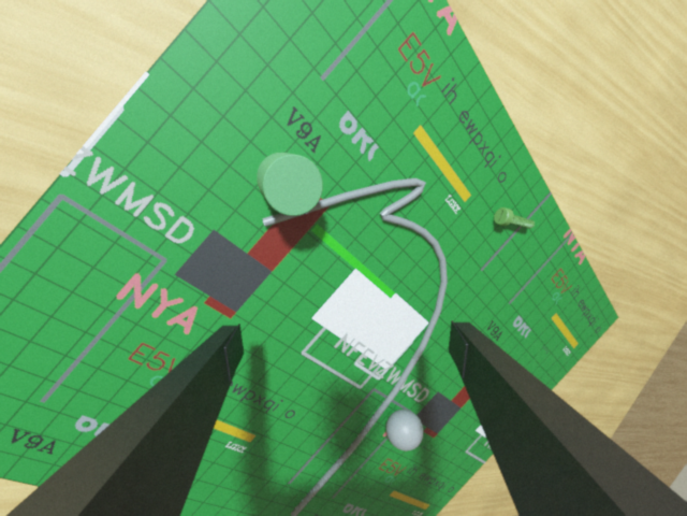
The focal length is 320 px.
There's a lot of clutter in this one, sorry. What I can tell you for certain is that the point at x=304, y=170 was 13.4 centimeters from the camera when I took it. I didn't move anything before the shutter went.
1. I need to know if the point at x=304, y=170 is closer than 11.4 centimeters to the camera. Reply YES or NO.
NO.
